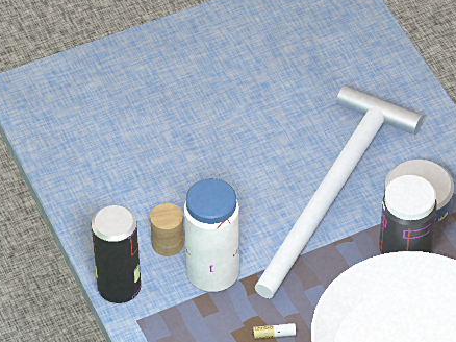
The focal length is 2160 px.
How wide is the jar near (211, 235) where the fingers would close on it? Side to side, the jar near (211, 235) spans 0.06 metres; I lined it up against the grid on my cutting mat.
The stated value is 0.06 metres.
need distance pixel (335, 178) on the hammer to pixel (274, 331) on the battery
Straight line: 0.23 metres.
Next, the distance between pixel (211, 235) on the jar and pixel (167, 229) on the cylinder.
I get 0.1 metres.
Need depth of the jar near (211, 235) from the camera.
2.42 metres from the camera.
